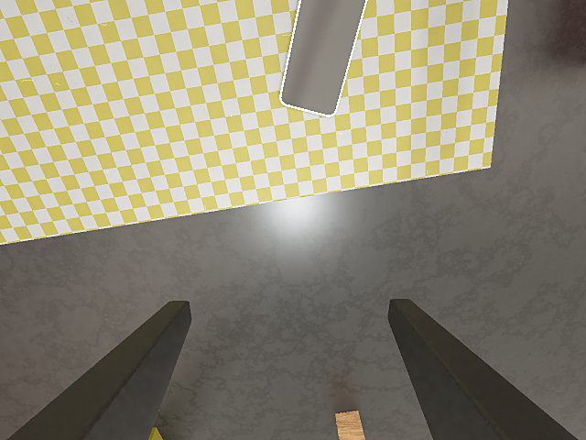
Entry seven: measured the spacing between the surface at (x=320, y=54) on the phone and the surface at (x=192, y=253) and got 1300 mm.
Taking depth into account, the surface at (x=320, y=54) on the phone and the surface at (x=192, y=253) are 1300 mm apart.
